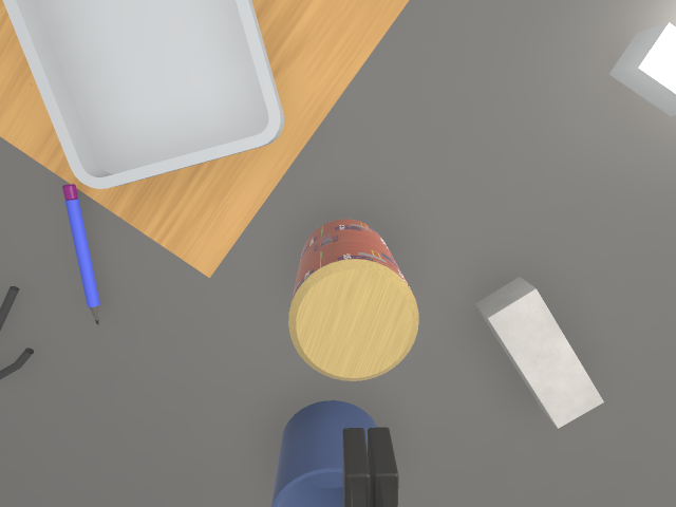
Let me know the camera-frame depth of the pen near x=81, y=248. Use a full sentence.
In camera coordinates, the pen near x=81, y=248 has a depth of 332mm.
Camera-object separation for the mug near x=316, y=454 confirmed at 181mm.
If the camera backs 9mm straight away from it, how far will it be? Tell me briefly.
That comes to 190mm.
